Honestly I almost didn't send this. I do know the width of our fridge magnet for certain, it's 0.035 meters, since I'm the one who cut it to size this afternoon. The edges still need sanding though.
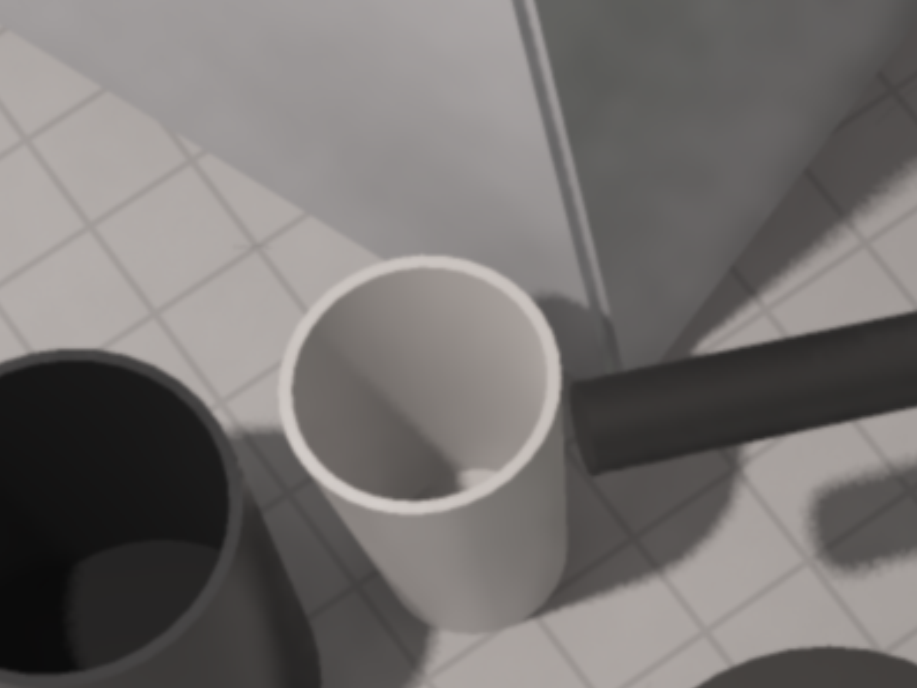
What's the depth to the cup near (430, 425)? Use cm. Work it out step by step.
True size ≈ 6.2 cm
Endpoints: (295, 451), (561, 441)
Apparent size = √((561 - 295)² + (451 - 441)²) = 266 px
Focal length ≈ 4850 px
Distance = focal length · true size / apparent size = 4850 · 6.2 / 266 = 113.0 cm
